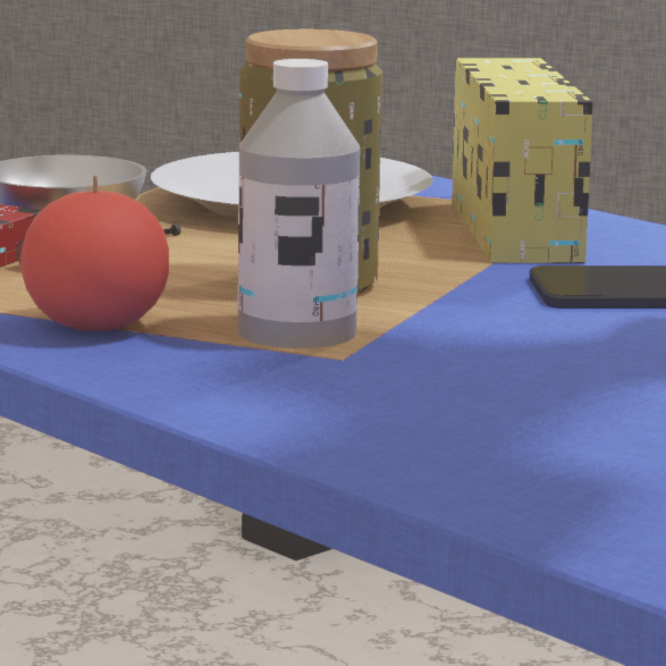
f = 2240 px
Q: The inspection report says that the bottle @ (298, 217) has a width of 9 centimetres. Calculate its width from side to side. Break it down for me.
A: True size = 9.0 cm (as stated)
No estimate is needed, so the answer is 9.0 cm.
